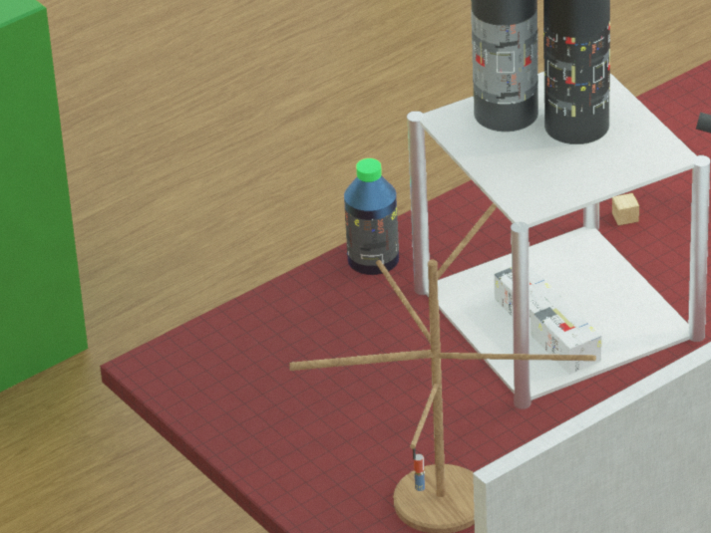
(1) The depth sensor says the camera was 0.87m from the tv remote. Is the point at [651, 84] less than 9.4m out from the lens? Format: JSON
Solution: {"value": true}
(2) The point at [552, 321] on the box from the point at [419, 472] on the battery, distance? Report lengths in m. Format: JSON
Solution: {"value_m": 0.5}
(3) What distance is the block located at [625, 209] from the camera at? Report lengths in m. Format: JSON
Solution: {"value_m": 4.2}
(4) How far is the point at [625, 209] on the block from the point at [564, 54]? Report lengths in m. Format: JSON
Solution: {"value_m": 0.4}
